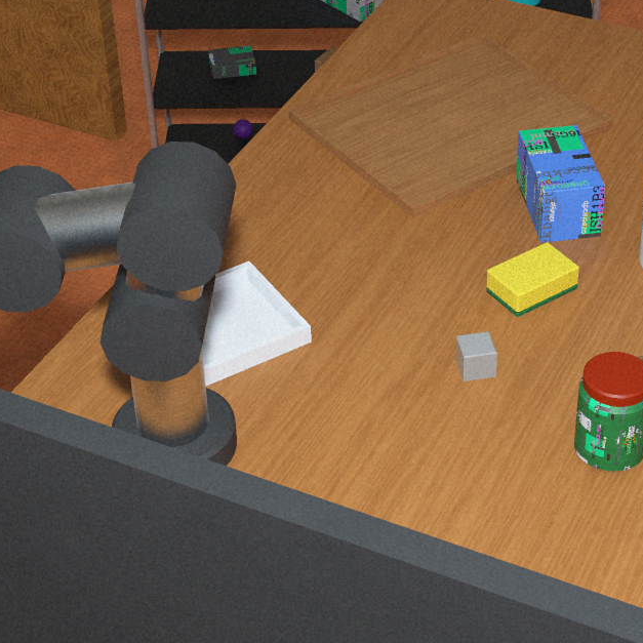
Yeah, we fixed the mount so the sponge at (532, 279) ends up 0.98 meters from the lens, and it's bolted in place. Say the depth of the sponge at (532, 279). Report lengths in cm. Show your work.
Depth = 98.0 cm (as stated)
No estimate is needed, so the answer is 98.0 cm.
